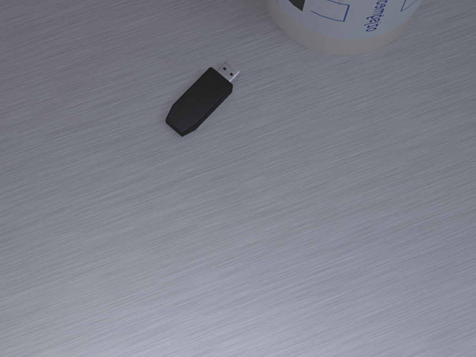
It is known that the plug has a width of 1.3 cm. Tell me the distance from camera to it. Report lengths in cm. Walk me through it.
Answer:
Actual span ~ 1.3 cm (given)
Opposite edges: (191, 85), (215, 109)
Span in pixels = sqrt((215 - 191)**2 + (109 - 85)**2) = 34 px
Focal length ~ 1120 px
Distance from the camera = focal length * actual span / span in pixels = 1120 * 1.3 / 34 = 42.8 cm
